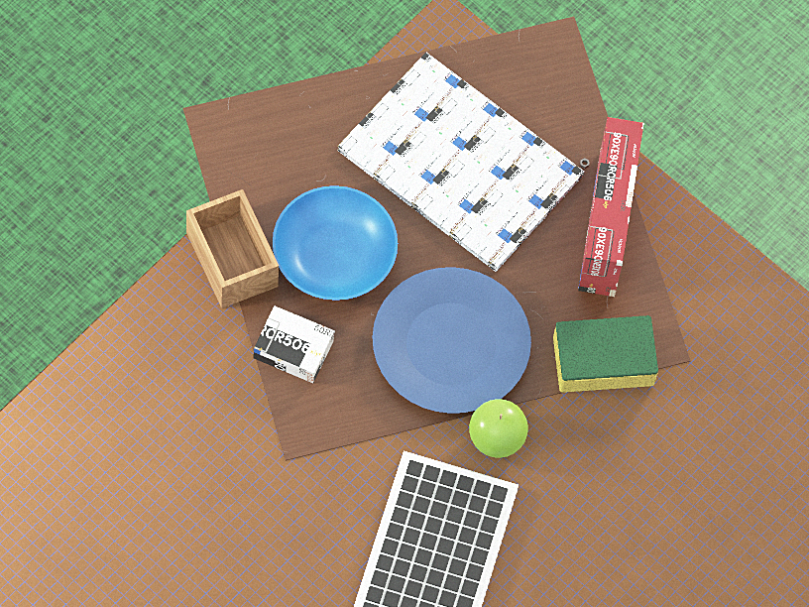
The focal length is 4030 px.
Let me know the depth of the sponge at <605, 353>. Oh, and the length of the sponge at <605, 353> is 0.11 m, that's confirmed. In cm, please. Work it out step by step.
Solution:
True size = 11.0 cm (as stated)
Edge pixels: (555, 357), (654, 350)
Apparent size = sqrt((654 - 555)^2 + (357 - 350)^2) = 99 px
Depth = focal length * true size / apparent size = 4030 * 11.0 / 99 = 447.8 cm
